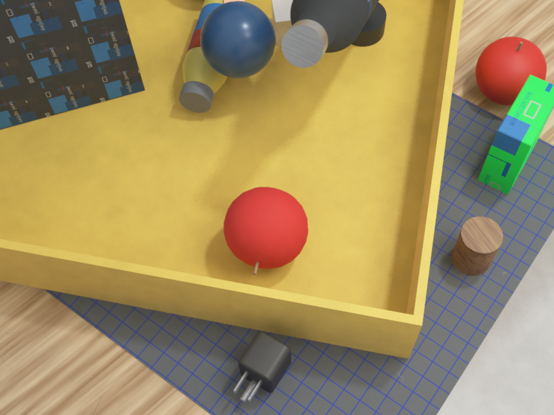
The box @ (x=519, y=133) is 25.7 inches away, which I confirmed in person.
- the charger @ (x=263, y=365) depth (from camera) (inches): 23.7
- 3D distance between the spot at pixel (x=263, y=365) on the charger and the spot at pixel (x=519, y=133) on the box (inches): 11.5
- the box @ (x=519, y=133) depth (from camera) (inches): 25.7
